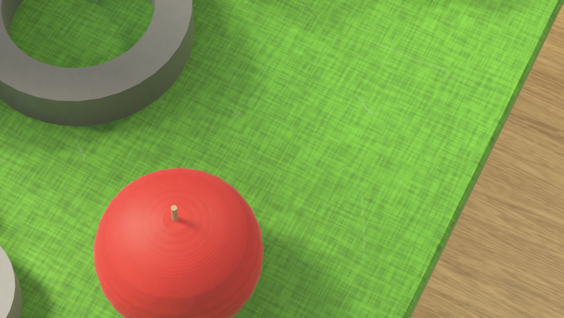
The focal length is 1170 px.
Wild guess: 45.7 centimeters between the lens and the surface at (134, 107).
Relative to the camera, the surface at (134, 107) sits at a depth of 57.6 centimeters.
